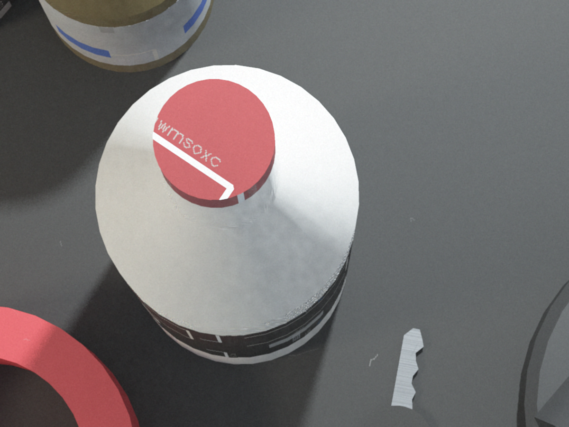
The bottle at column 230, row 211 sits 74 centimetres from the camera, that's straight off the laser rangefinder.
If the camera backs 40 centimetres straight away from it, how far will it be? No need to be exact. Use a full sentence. Going by the figure you gave, it's 114 centimetres.
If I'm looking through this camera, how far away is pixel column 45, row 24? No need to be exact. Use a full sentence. The scene depth at pixel column 45, row 24 is 105 centimetres.
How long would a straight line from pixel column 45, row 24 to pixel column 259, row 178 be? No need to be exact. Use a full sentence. In the real scene, pixel column 45, row 24 and pixel column 259, row 178 are separated by 36 centimetres, point to point.
